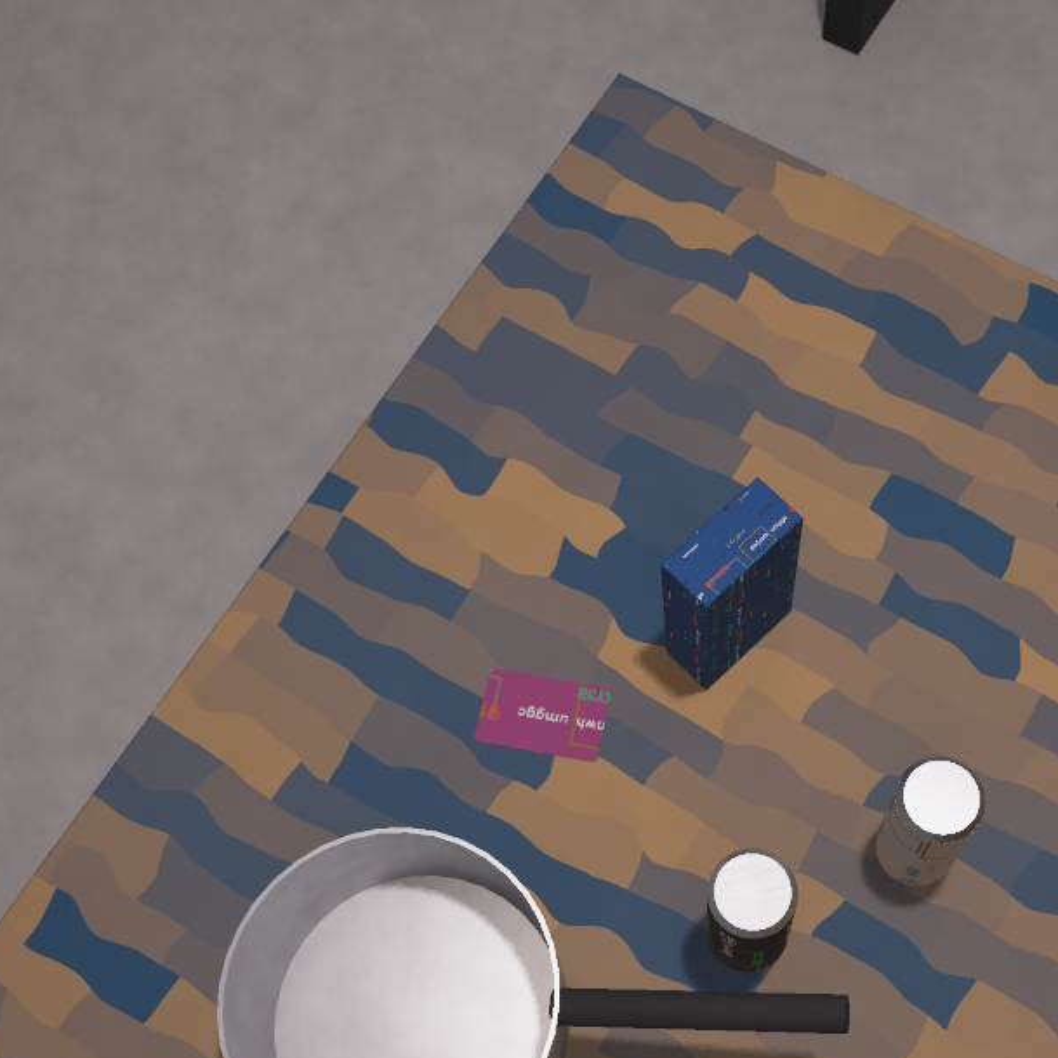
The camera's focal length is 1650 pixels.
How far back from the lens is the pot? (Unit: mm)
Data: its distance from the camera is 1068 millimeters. 1068
